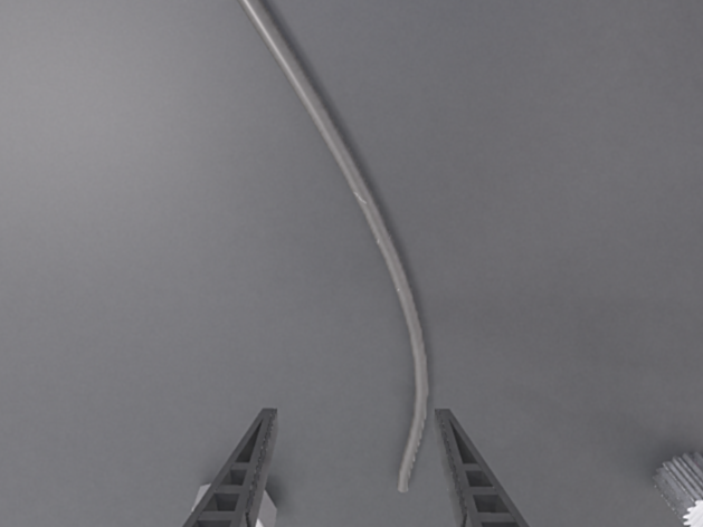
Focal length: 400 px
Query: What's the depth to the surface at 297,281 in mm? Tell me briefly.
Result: Estimated at 156 millimeters.
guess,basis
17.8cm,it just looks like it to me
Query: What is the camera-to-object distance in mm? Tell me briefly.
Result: 156 millimeters, roughly.
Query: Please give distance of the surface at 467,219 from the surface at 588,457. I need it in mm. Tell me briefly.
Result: Around 145 millimeters.
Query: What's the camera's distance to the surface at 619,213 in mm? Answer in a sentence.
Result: The surface at 619,213 sits about 146 millimeters away.
